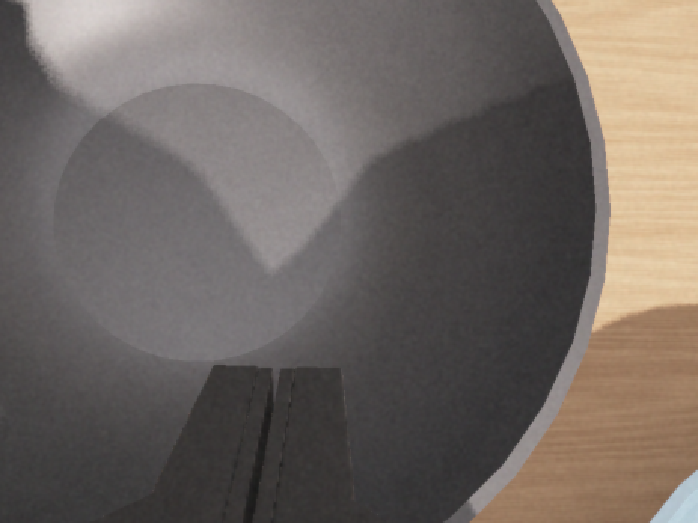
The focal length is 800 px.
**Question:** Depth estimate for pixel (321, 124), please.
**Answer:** 195 mm

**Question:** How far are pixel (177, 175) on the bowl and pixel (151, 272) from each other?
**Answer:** 23 mm

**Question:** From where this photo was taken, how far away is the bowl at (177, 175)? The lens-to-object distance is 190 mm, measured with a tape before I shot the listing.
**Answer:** 190 mm

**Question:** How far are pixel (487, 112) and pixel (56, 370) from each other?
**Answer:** 111 mm

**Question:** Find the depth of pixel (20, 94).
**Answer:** 181 mm

